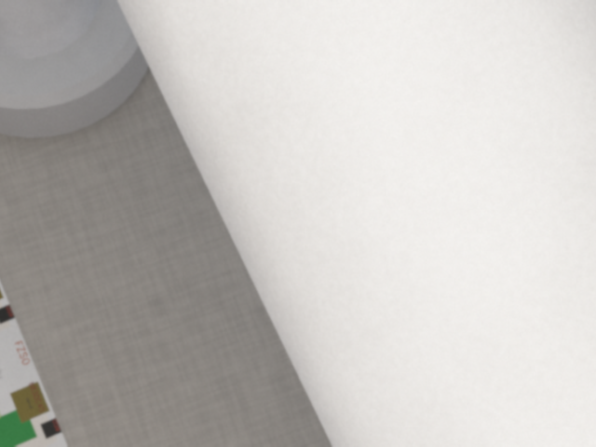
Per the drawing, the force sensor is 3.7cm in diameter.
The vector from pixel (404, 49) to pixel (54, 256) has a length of 44.6cm.
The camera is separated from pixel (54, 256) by 59.3cm.
